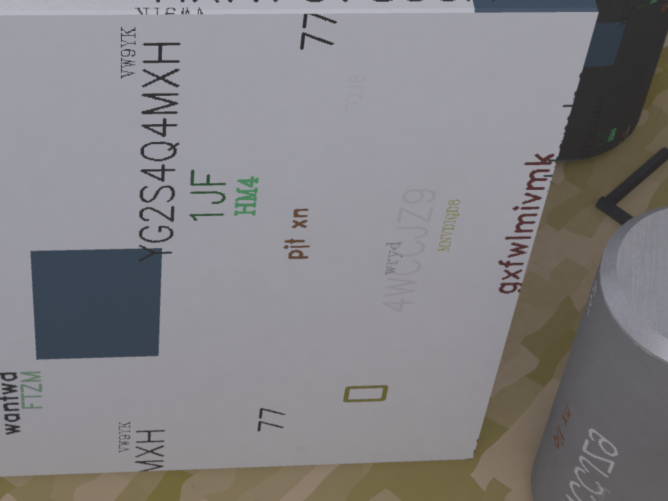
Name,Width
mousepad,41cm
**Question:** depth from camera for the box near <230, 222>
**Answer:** Approximately 50.7cm.

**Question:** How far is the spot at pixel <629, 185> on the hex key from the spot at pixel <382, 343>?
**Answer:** Approximately 18.7cm.

